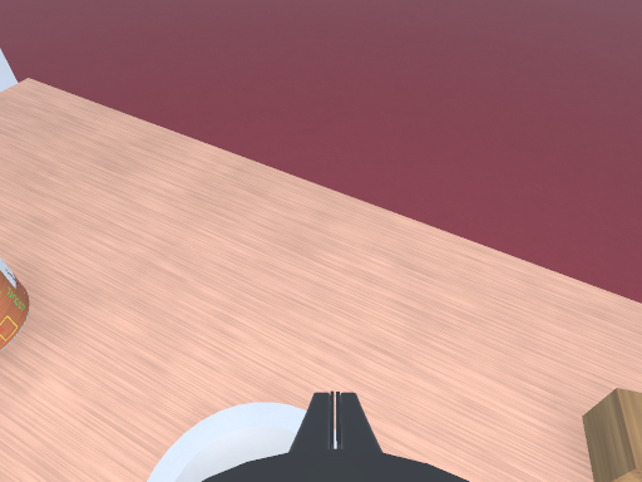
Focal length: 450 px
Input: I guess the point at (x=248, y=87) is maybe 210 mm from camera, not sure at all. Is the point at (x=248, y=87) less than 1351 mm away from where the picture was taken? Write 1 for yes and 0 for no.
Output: 0
